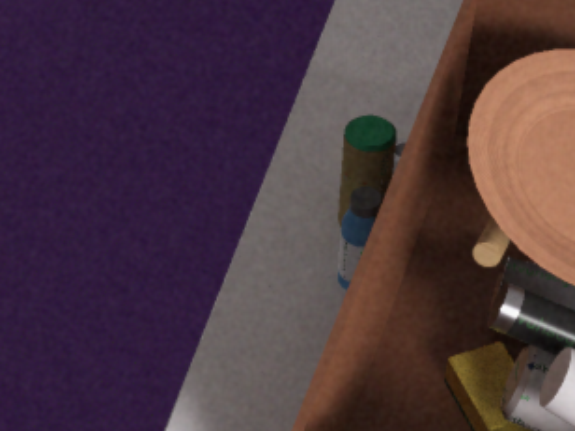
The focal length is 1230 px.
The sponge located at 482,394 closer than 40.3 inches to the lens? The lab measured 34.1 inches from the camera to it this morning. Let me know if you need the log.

yes

